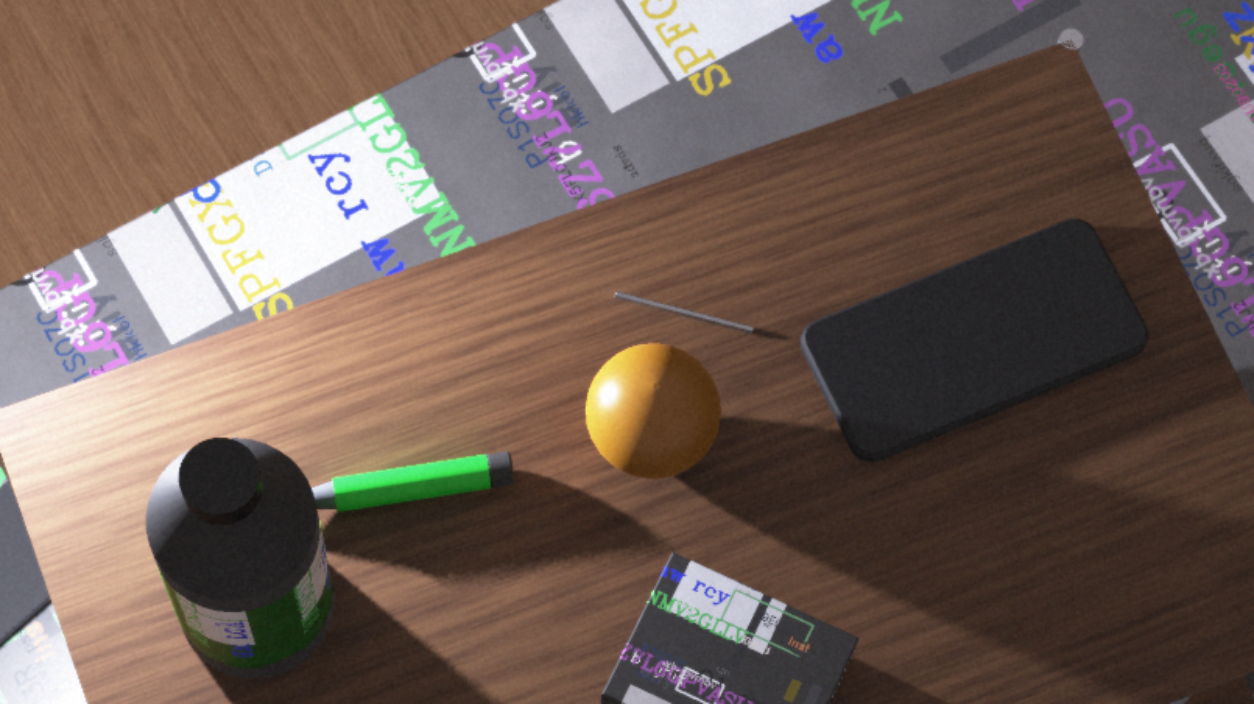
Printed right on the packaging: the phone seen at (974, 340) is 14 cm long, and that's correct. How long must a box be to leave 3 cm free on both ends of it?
20 cm.
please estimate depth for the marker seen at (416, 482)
117.7 cm.
